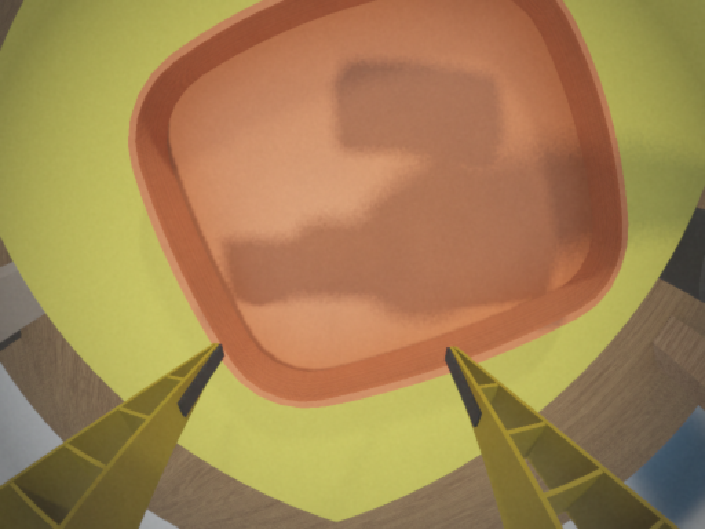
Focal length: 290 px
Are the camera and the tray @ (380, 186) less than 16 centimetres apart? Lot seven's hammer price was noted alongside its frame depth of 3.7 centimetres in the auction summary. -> yes
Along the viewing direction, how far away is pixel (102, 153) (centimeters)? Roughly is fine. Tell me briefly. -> 13 centimetres.
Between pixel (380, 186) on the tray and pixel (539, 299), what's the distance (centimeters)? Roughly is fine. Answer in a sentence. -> My estimate is 11 centimetres.
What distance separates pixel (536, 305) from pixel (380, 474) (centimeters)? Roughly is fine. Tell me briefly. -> roughly 19 centimetres
